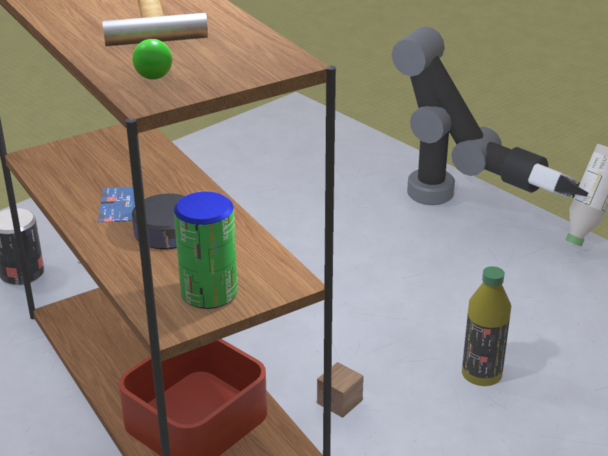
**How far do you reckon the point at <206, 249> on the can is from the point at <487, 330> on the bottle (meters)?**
0.501 m

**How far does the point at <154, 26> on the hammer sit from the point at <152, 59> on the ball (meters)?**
0.102 m

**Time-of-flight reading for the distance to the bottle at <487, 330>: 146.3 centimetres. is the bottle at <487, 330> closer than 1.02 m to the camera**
no

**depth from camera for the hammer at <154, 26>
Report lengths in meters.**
1.11 m

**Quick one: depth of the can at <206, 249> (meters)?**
1.141 m

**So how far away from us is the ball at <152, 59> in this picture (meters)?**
1.021 m

